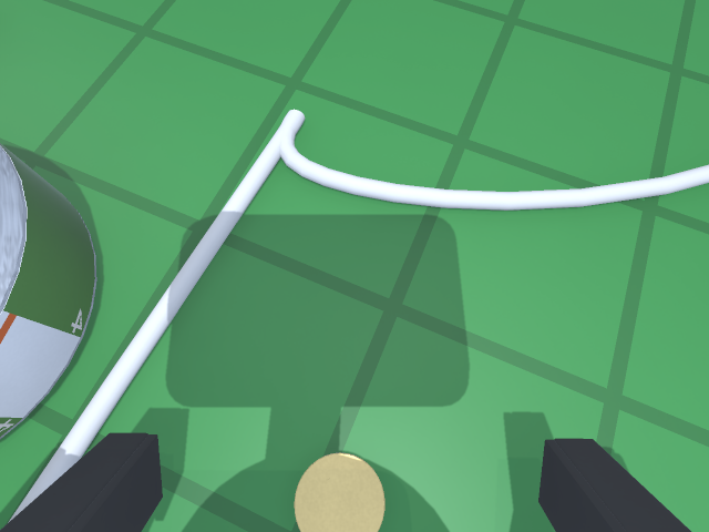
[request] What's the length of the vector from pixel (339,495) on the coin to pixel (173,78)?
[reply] 0.137 m
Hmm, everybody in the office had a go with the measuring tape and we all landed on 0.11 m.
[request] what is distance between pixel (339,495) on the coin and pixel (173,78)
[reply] 0.11 m
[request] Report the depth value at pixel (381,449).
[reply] 0.08 m
